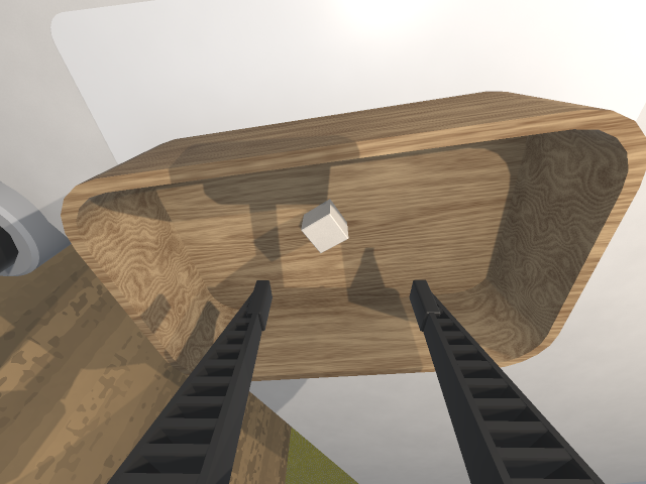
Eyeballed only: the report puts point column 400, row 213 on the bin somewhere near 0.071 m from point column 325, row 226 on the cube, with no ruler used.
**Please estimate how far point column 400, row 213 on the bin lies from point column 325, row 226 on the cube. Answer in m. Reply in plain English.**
About 0.062 m apart.

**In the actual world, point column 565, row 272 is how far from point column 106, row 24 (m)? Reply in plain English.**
0.291 m or so.

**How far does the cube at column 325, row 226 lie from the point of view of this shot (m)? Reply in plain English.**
It's 0.184 m away.

